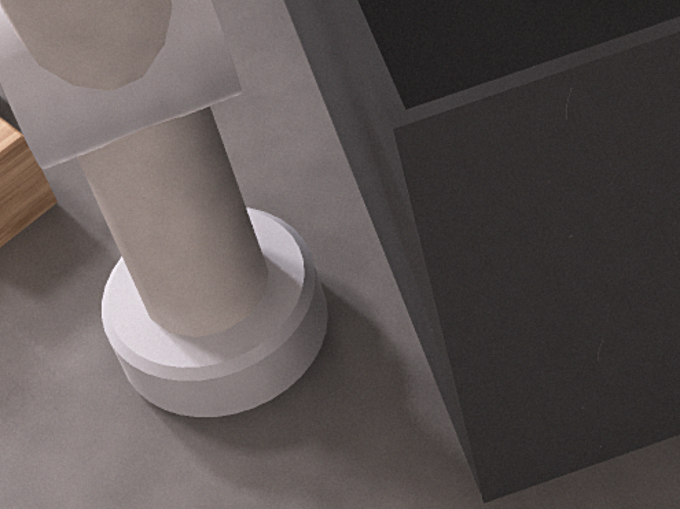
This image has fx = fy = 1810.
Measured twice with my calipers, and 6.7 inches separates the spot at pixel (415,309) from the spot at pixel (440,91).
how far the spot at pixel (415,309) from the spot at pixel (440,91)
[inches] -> 6.7
